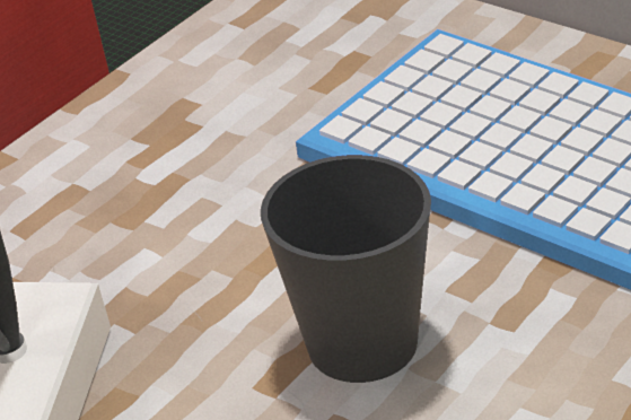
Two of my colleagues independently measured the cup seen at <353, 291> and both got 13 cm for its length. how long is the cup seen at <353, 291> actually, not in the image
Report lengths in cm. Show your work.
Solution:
Actual span = 13.0 cm (as stated)
So the length is 13.0 cm.
